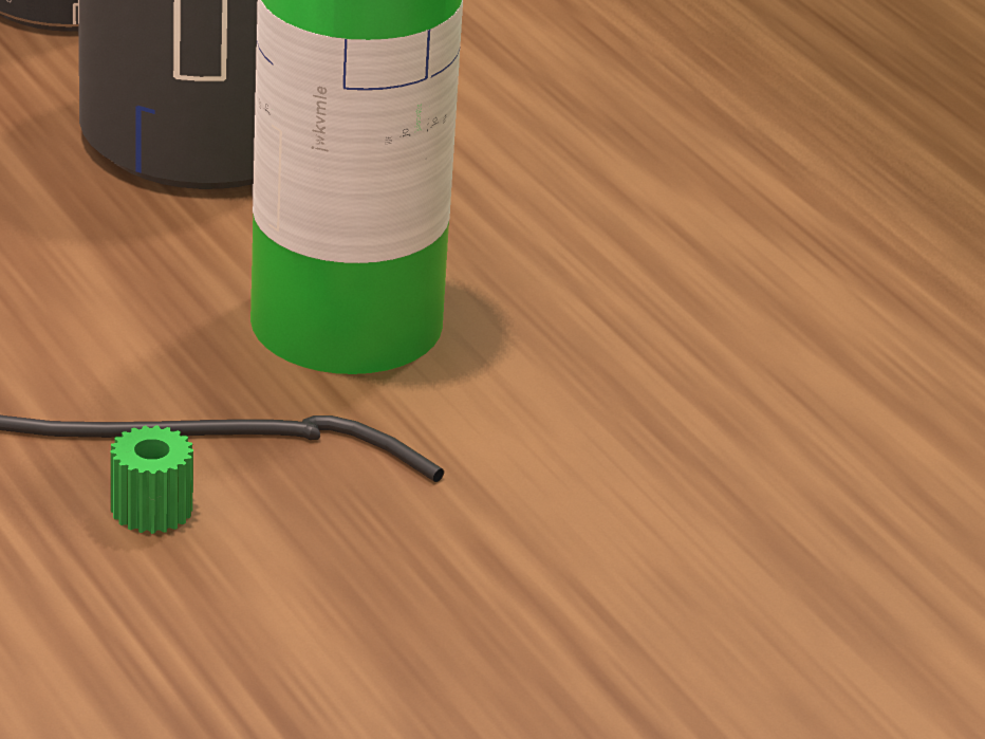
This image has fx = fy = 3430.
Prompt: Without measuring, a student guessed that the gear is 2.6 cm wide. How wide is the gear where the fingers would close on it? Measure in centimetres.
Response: About 2.3 cm.

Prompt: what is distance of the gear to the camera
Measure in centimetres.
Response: About 96.5 cm.

